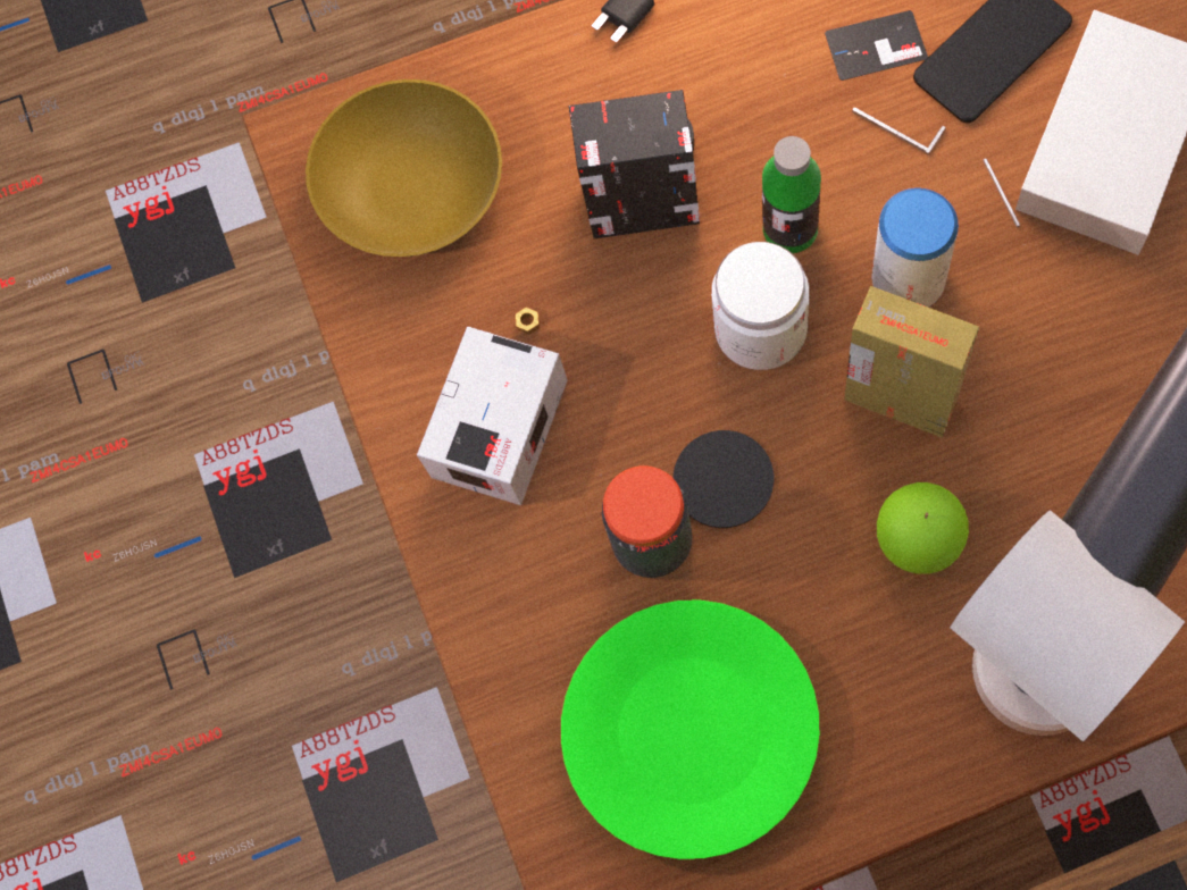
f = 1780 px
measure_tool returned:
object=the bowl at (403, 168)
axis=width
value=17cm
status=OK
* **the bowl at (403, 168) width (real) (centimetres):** 17
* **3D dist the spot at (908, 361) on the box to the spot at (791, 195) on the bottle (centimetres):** 19
